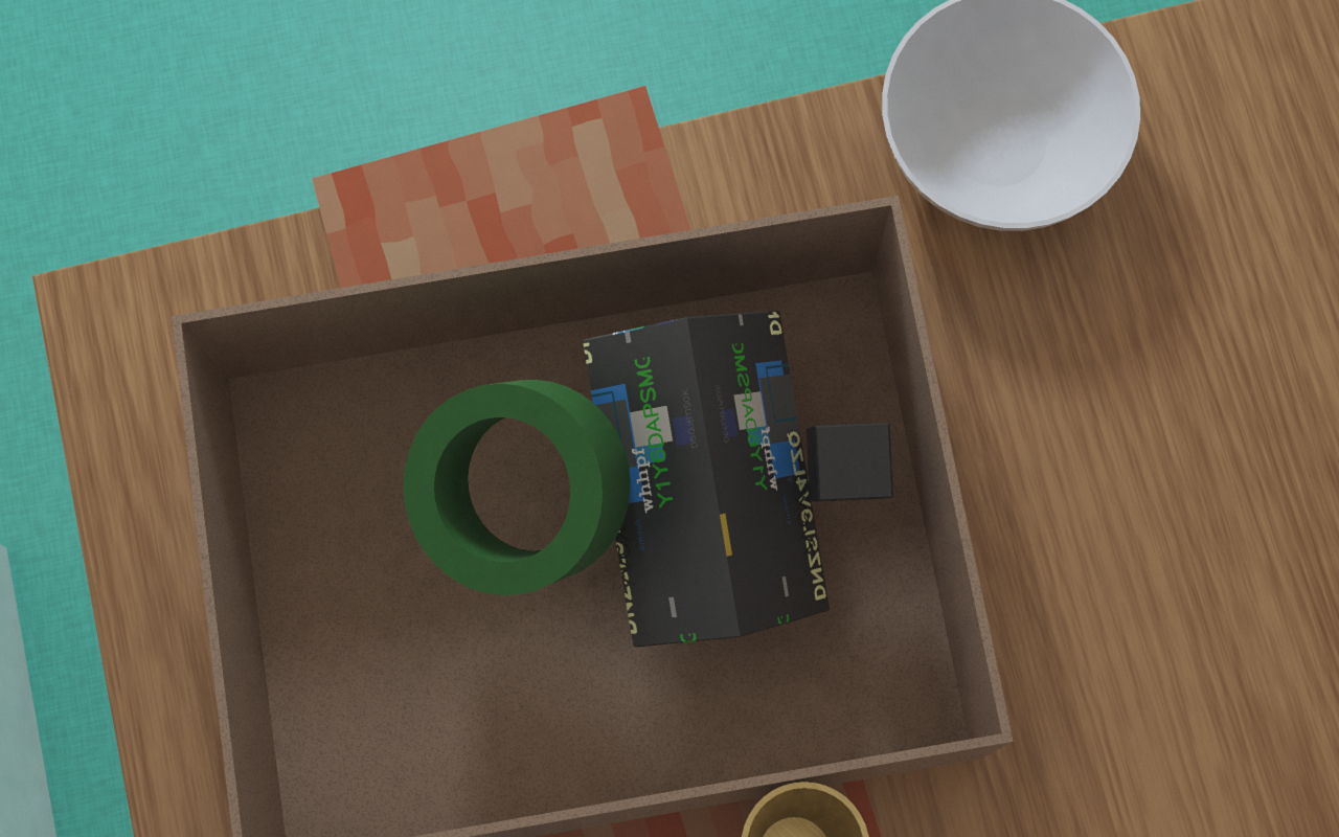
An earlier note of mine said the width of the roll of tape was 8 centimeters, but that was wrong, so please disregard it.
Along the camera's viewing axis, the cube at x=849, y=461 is 109 centimeters out.
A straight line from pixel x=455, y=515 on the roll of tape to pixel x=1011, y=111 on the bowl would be 43 centimeters long.
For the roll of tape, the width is 12 centimeters.
